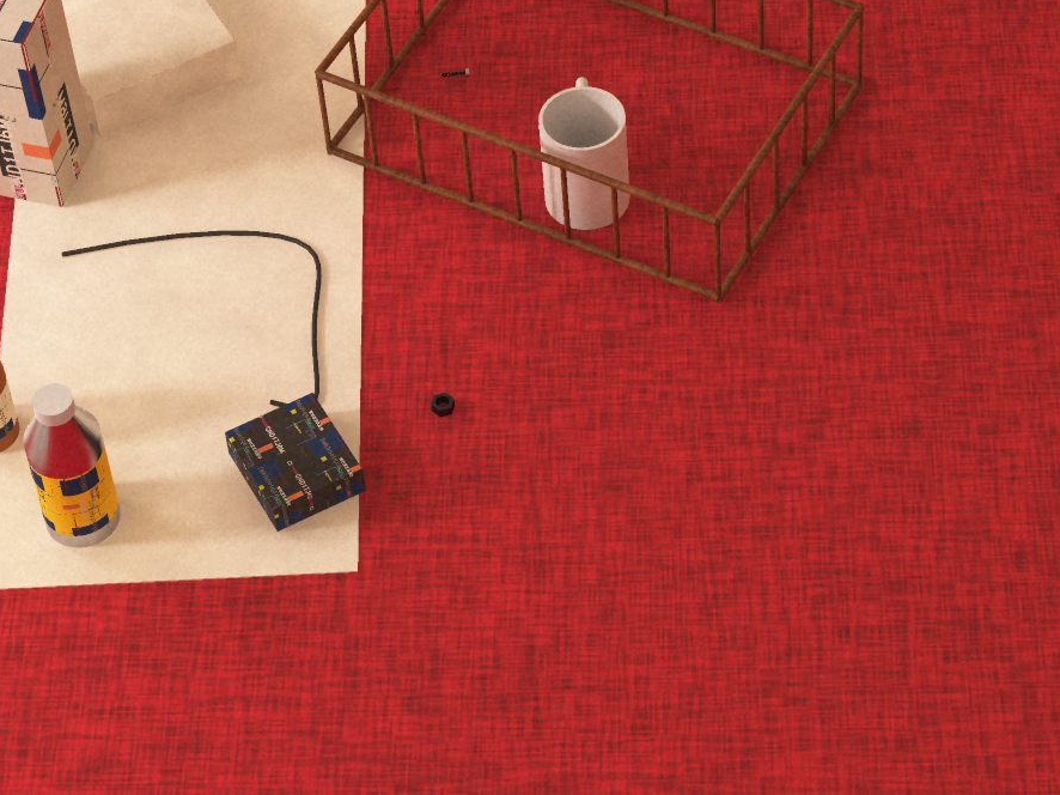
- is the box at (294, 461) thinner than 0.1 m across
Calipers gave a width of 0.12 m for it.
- No.
